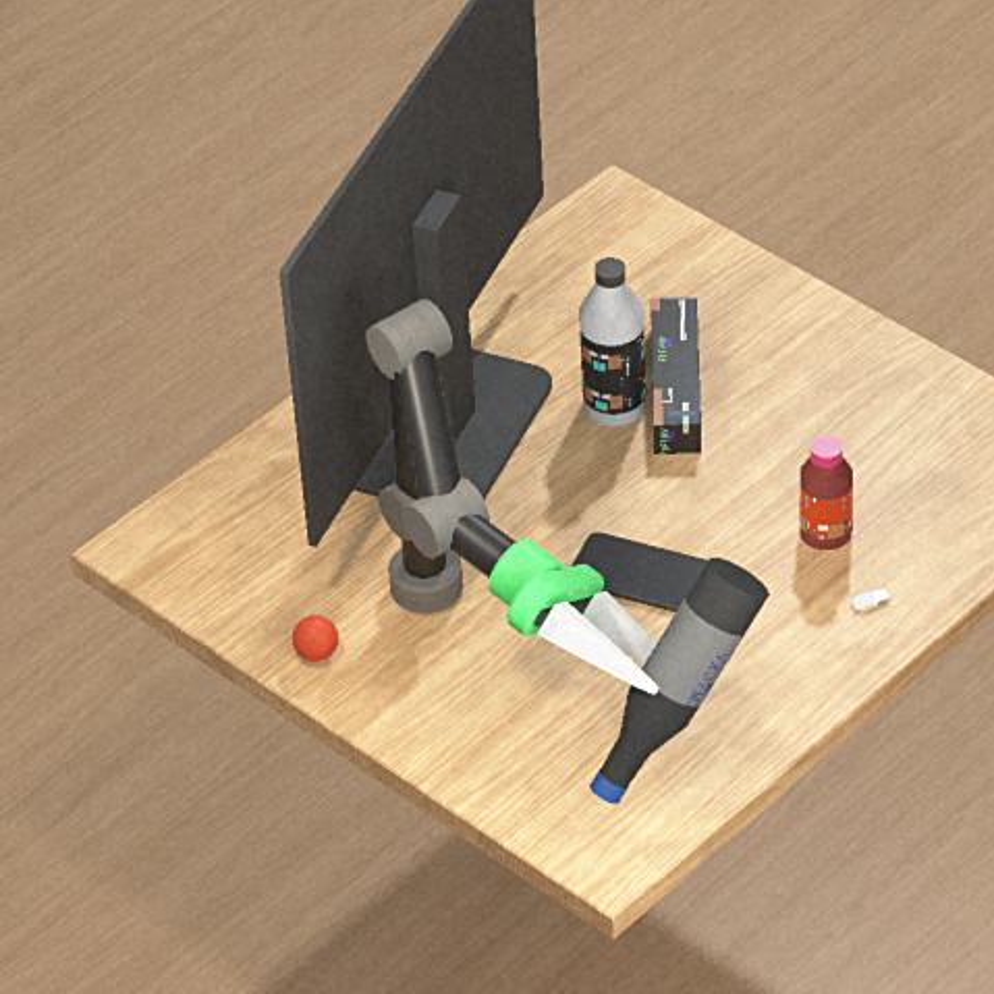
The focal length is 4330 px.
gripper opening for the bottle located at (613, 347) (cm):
6
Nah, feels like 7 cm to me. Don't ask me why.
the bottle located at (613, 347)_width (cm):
6
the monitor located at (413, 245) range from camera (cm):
401
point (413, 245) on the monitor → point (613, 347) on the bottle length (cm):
24
